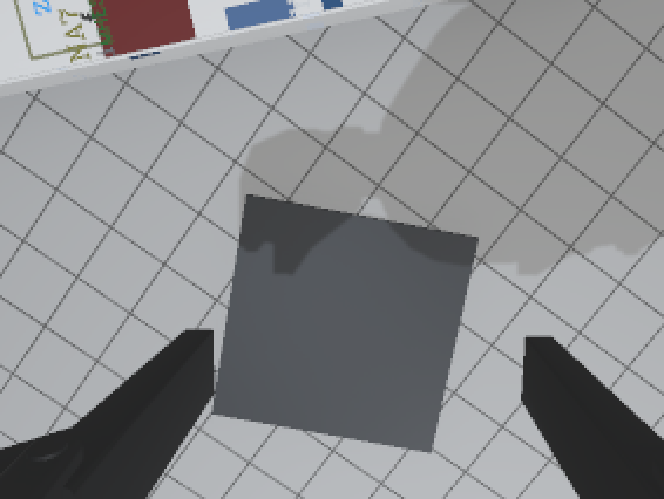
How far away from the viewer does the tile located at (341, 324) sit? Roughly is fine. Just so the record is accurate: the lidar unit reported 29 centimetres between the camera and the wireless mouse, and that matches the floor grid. 19 centimetres
